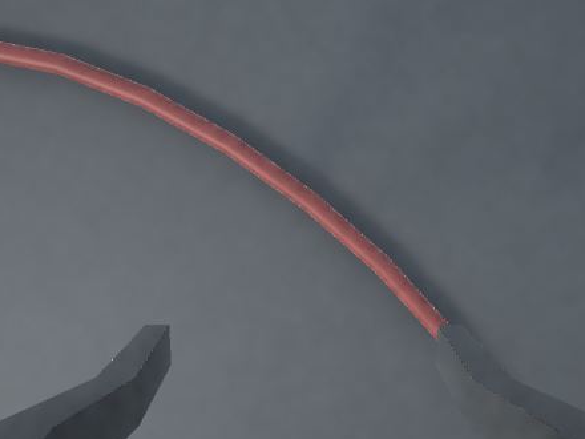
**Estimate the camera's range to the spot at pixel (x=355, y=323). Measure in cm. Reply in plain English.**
The z-distance from the camera to the spot at pixel (x=355, y=323) is 18.4 centimetres.

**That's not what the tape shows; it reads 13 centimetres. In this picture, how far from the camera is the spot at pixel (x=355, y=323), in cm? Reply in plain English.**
The camera is separated from the spot at pixel (x=355, y=323) by 13 centimetres.

